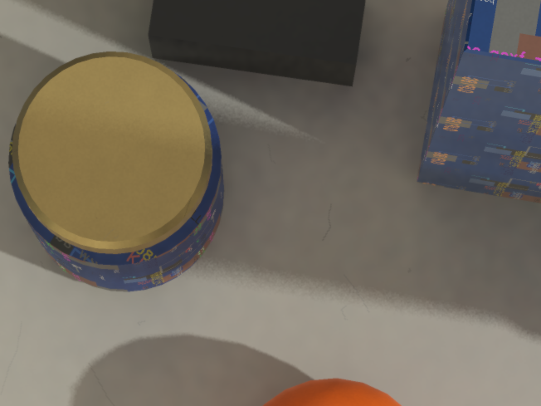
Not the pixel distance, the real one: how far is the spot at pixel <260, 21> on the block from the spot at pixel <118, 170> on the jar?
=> 92 mm.
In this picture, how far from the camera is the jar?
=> 855 mm.
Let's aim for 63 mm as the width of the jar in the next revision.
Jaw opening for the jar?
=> 64 mm.
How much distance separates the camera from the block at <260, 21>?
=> 918 mm.
